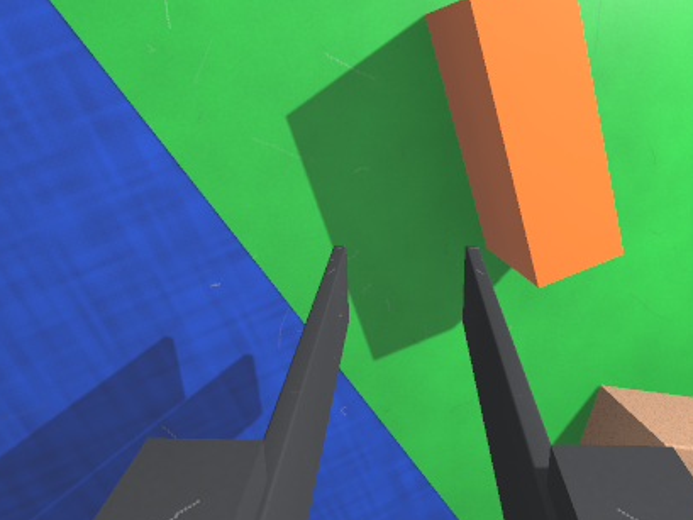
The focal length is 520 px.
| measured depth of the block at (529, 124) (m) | 0.133 |
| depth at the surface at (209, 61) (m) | 0.153 |
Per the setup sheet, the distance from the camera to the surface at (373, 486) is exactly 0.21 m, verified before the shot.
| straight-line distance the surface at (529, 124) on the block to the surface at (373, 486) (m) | 0.15 |
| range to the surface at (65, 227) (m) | 0.161 |
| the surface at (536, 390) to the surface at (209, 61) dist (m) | 0.169 |
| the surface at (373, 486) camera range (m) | 0.21 |
